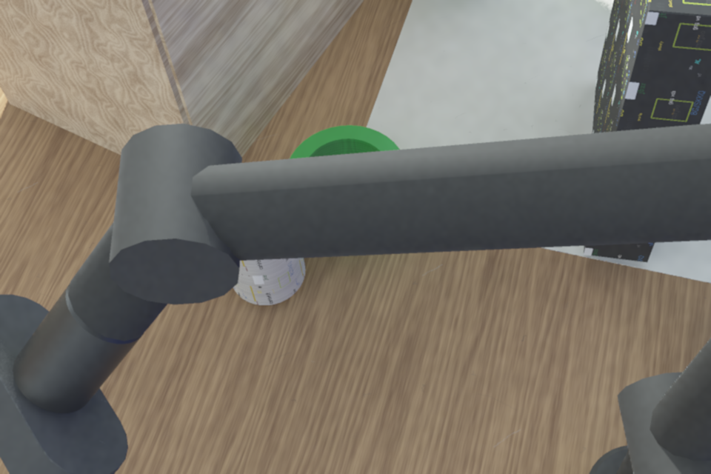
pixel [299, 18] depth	89.4 centimeters
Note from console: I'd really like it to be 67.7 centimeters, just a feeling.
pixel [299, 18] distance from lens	89.4 centimeters
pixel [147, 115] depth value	81.7 centimeters
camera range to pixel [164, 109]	79.1 centimeters
